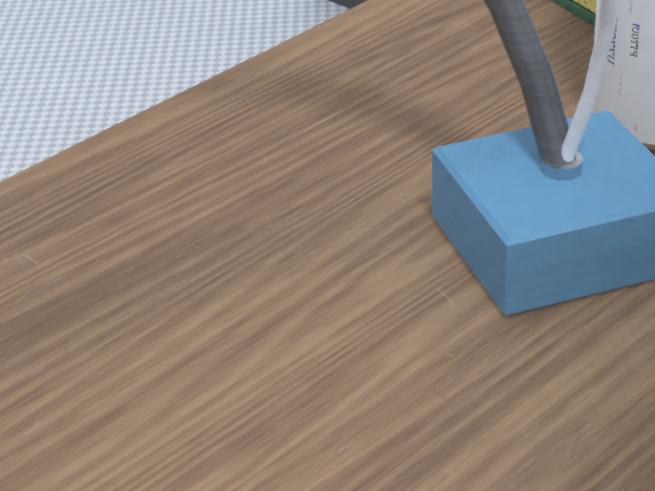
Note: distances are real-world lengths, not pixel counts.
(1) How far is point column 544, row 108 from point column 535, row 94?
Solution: roughly 0.6cm
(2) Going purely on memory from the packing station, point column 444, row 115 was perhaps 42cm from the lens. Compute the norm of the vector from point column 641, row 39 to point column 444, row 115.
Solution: roughly 9.9cm
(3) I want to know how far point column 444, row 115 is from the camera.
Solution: roughly 66.4cm
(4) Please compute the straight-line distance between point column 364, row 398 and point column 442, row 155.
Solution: roughly 11cm
